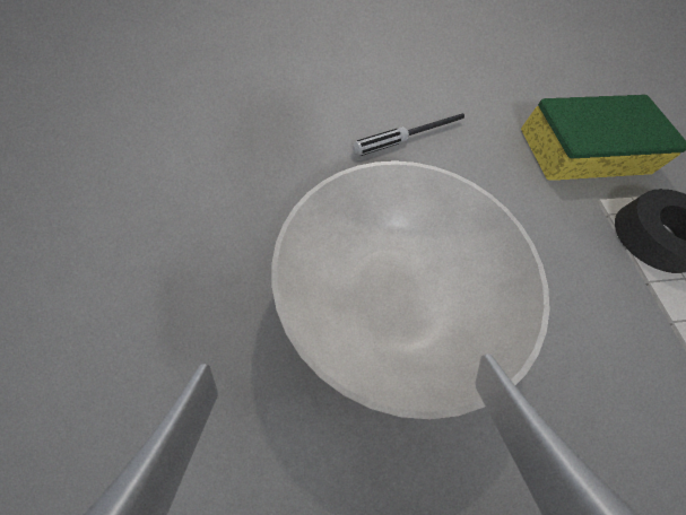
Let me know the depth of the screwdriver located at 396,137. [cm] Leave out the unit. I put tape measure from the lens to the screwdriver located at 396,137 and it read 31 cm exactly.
31
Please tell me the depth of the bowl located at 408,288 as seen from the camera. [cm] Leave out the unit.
24.3
